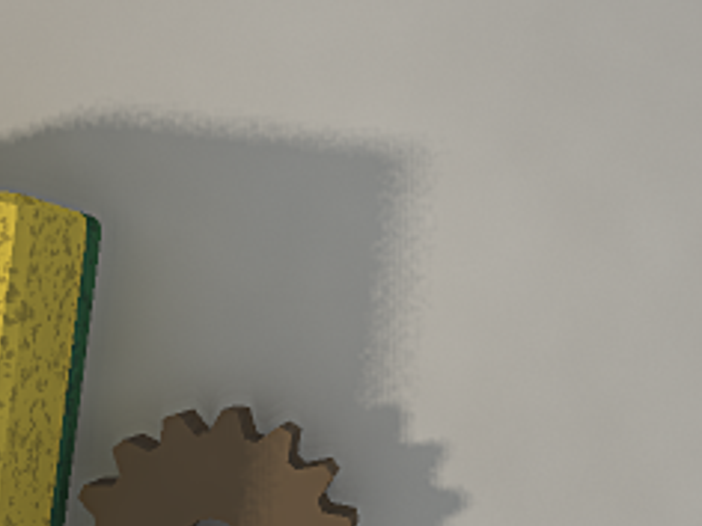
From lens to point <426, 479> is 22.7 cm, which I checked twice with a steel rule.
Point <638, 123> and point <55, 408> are 15.8 cm apart.
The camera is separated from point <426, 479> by 22.7 cm.
